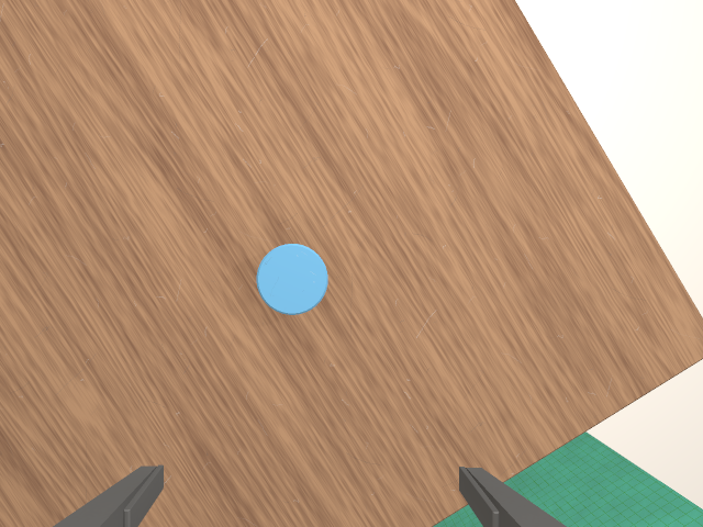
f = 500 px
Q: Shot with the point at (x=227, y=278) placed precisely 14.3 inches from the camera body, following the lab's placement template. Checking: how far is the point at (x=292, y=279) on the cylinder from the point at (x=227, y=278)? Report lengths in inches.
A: 2.2 inches
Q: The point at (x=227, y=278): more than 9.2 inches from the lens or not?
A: yes
